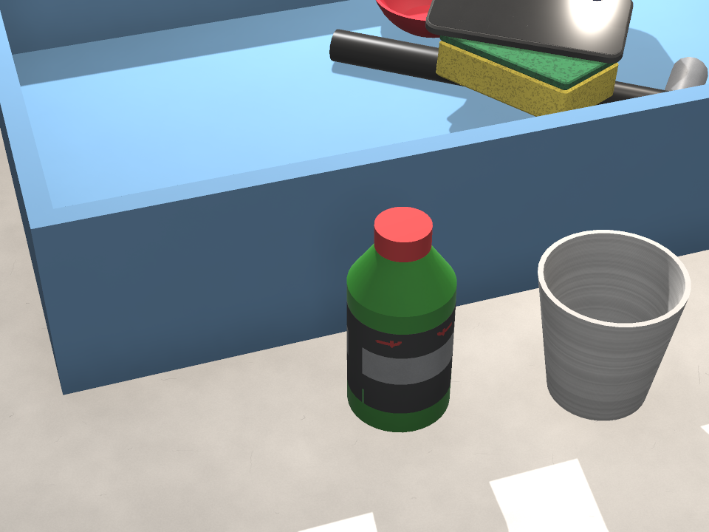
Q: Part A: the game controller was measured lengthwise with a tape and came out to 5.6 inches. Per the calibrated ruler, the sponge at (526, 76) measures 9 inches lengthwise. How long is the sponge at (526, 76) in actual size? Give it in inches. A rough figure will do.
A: 9 inches.
